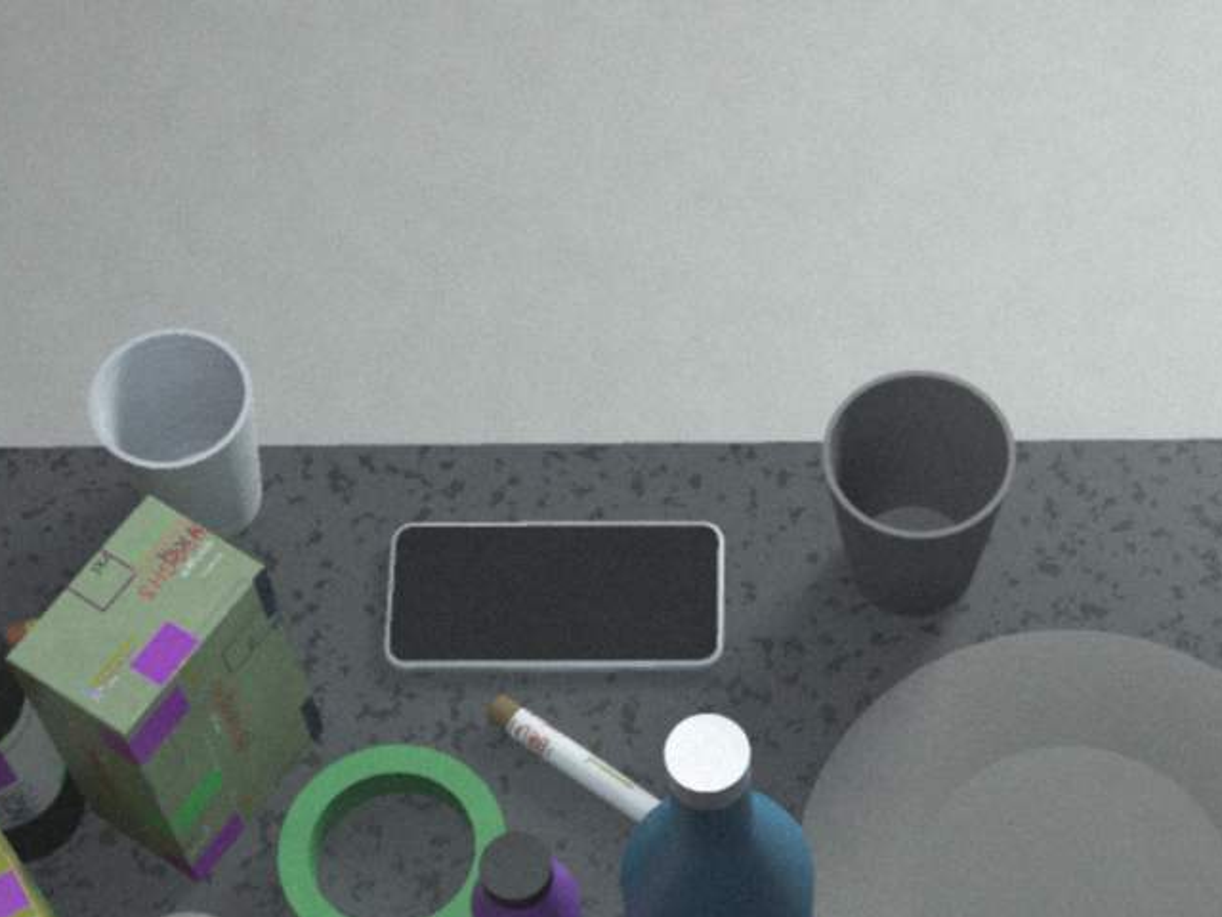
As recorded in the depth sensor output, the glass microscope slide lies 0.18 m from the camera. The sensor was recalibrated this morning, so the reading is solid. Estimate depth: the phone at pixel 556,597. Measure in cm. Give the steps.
True span ≈ 16.0 cm
Edge pixels: (388, 598), (722, 595)
Span in pixels = √((722 − 388)² + (598 − 595)²) = 334 px
Focal length ≈ 2910 px
Distance = focal length × true span / span in pixels = 2910 × 16.0 / 334 = 139.4 cm
